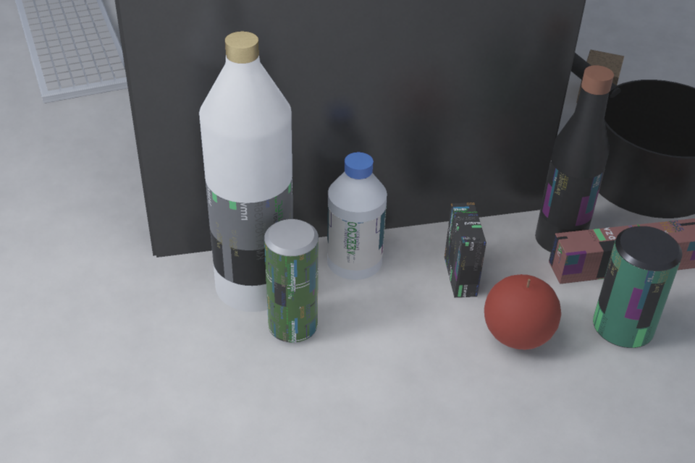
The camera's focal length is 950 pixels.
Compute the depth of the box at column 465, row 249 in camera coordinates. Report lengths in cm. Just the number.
100.9

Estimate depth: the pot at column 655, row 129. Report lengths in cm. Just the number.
127.6

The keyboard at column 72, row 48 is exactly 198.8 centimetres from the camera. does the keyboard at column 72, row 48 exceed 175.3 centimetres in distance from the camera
yep

